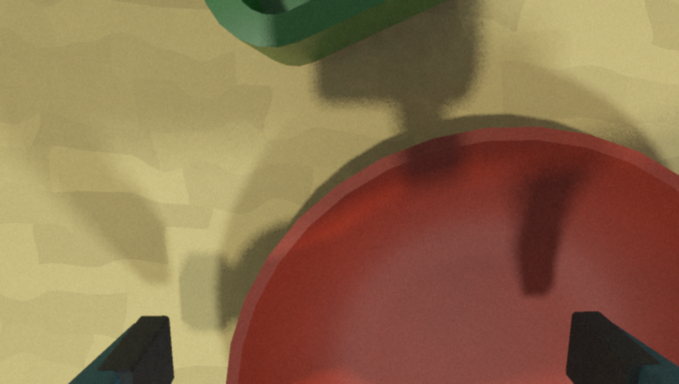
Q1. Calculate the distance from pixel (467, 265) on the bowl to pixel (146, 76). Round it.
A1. 11 cm.

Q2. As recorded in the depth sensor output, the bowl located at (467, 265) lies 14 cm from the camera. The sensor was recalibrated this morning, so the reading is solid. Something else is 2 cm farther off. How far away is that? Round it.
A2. 16 cm.

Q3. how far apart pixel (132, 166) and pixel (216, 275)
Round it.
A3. 4 cm.

